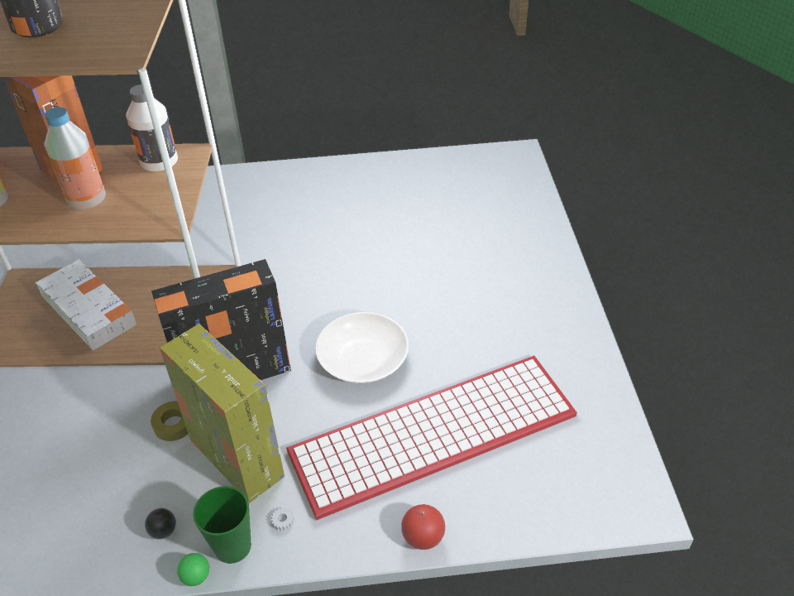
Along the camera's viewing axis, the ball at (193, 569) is 44.1 in out.
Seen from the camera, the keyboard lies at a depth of 50.7 in.
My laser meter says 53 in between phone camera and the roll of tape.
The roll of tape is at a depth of 53 in.
